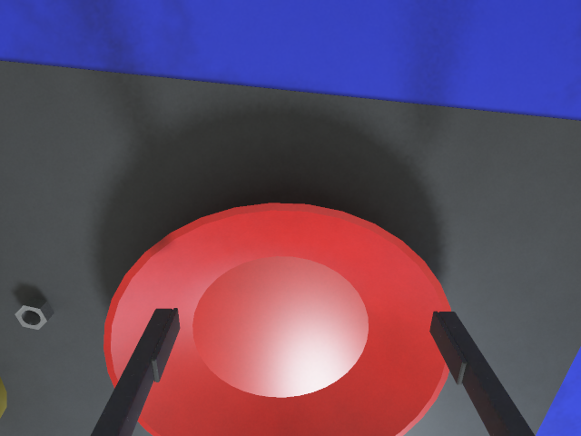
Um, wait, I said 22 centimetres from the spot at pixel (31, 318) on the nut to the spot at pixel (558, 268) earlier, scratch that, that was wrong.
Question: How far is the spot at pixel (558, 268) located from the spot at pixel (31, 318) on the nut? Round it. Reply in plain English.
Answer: The straight-line distance between the spot at pixel (31, 318) on the nut and the spot at pixel (558, 268) is 26 centimetres.

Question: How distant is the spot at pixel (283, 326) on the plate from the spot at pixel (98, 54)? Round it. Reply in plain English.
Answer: The 3D distance between the spot at pixel (283, 326) on the plate and the spot at pixel (98, 54) comes to 14 centimetres.

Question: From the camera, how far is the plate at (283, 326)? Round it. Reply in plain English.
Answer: The plate at (283, 326) is at a depth of 19 centimetres.

